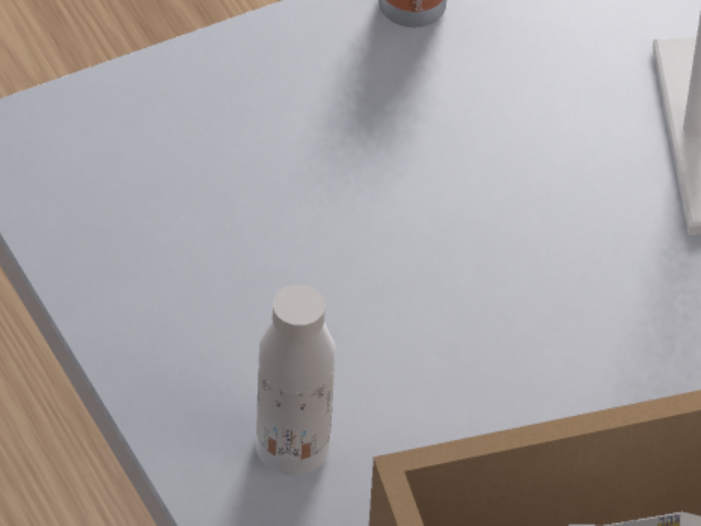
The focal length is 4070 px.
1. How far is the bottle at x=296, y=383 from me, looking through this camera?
2.35 m.
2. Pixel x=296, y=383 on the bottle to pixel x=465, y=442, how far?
0.12 m.
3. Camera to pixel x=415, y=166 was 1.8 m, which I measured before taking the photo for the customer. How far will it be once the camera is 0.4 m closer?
1.4 m.
